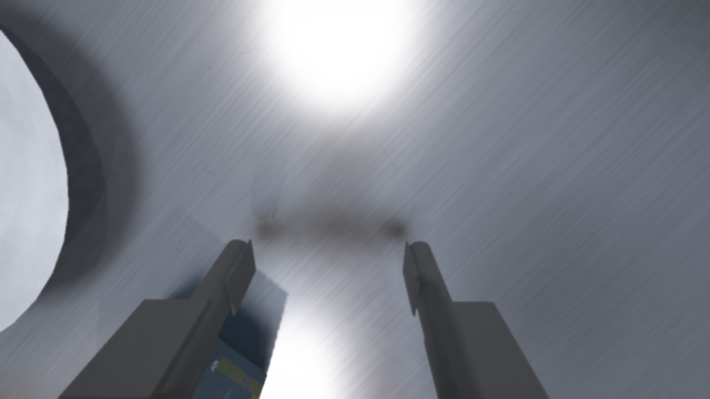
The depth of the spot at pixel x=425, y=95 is 14.3 cm.
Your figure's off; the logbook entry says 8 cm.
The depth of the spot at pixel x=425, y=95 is 8 cm.
